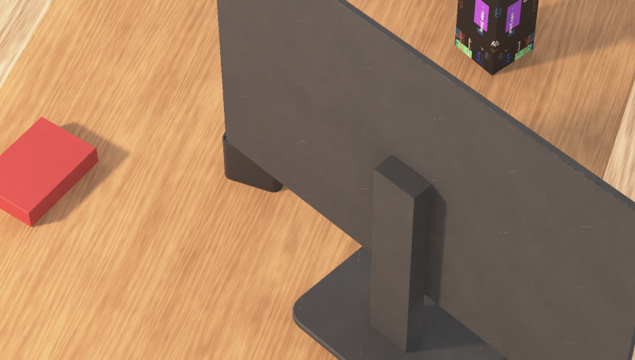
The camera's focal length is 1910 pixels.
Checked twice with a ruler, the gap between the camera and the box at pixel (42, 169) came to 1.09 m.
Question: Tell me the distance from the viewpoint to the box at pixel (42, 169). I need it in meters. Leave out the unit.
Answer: 1.09

